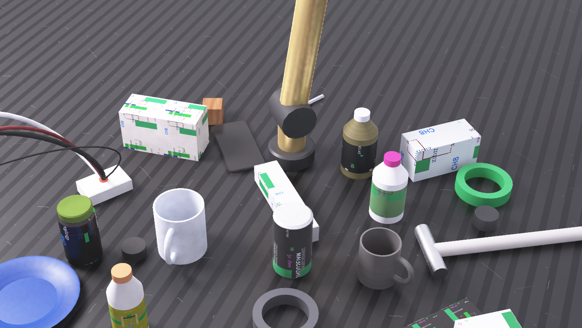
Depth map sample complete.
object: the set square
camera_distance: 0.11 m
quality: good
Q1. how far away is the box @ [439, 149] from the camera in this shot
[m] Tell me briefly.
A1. Relative to the camera, the box @ [439, 149] sits at a depth of 1.55 m.

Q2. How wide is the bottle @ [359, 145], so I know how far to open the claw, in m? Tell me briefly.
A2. Width-wise, the bottle @ [359, 145] comes in at 0.06 m.

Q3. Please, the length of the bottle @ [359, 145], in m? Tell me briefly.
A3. The longest visible dimension of the bottle @ [359, 145] is 0.15 m.

